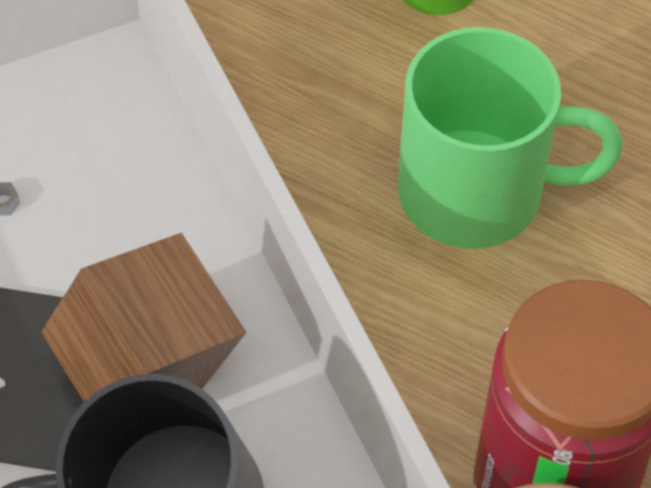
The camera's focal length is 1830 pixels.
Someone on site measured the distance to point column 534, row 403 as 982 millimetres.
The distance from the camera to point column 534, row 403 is 982 millimetres.
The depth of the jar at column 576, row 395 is 983 millimetres.
